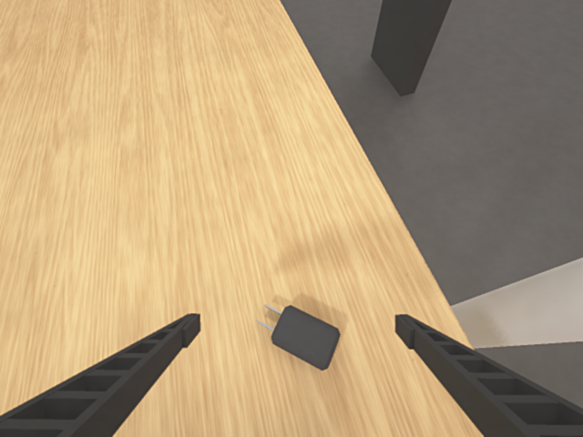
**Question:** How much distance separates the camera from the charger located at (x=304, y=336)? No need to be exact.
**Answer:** About 18 centimetres

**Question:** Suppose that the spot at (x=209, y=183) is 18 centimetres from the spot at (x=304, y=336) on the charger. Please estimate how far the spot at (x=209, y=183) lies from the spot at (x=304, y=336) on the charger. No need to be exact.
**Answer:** 18 centimetres

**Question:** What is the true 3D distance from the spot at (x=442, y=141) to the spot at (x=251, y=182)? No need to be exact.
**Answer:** About 121 centimetres

